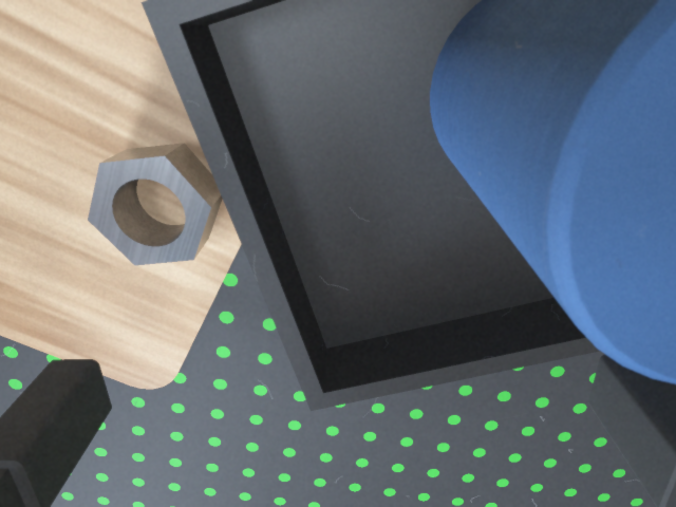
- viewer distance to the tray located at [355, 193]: 11.6 centimeters
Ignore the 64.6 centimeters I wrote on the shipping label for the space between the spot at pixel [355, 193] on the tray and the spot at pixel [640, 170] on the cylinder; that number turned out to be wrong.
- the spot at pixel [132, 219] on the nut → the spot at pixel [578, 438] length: 15.5 centimeters
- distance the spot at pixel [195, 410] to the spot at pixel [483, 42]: 13.7 centimeters
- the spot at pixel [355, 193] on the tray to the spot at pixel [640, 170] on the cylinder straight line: 8.1 centimeters
